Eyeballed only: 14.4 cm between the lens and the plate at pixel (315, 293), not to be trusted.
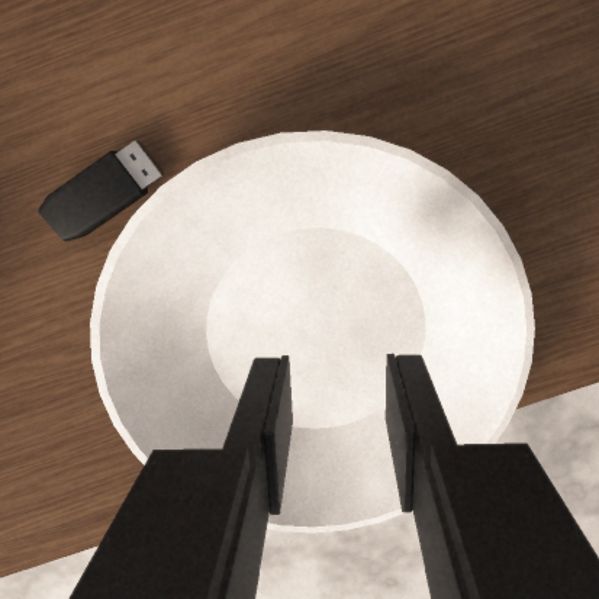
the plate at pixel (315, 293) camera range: 16.8 cm.
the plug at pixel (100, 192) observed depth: 15.2 cm.
